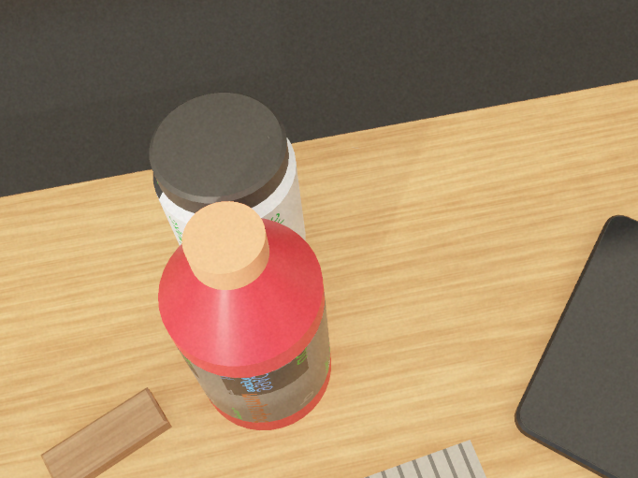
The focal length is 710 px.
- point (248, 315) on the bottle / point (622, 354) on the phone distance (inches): 8.1
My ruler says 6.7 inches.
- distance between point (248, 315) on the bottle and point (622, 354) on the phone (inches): 6.7
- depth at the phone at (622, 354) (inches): 11.7
